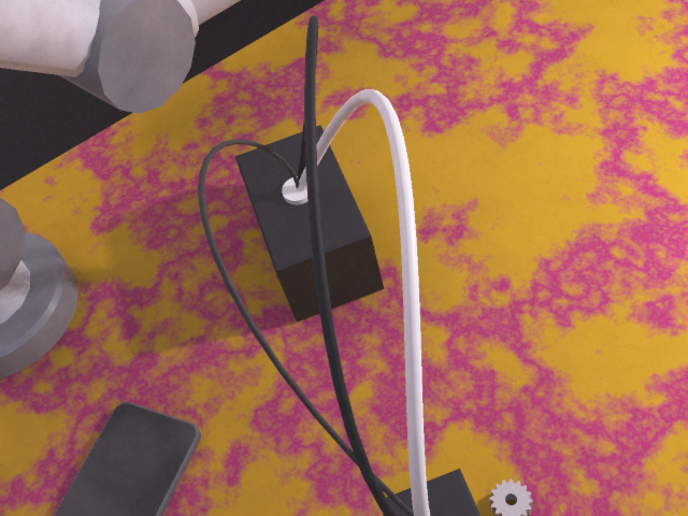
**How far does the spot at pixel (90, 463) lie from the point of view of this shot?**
64 cm

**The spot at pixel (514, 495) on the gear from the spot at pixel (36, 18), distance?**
48 cm

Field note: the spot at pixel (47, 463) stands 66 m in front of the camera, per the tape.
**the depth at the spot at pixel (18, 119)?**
234 cm

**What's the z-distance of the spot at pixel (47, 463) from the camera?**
Roughly 66 cm. The 66 m figure must have the wrong number or unit.

